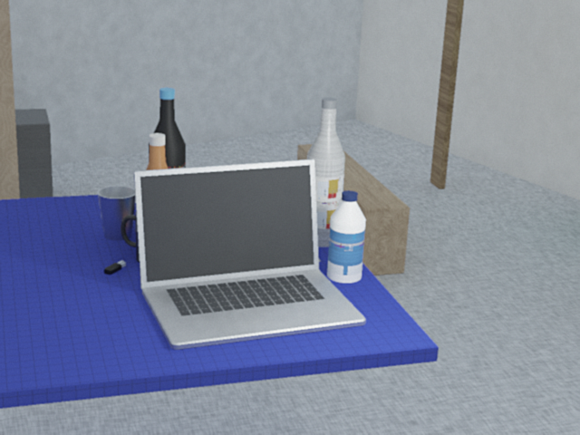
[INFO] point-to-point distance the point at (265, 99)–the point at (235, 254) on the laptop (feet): 12.5
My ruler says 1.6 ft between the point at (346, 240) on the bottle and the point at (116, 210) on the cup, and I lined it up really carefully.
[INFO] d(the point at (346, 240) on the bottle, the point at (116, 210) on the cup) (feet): 1.6
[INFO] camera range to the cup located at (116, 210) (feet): 6.7
